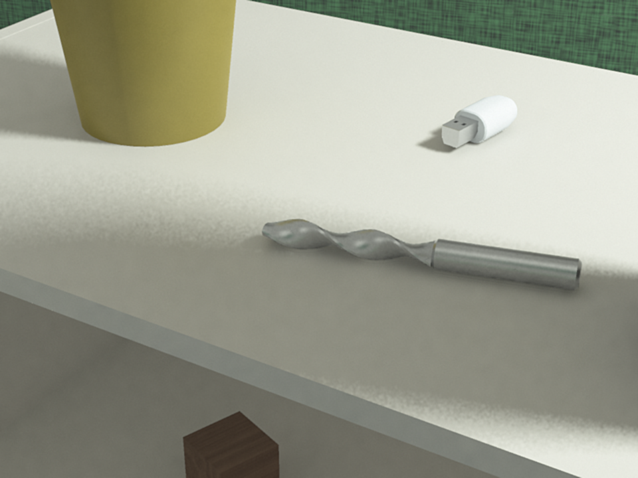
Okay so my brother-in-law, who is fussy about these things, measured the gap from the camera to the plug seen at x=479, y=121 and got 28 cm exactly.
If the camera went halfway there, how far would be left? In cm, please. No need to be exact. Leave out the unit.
14
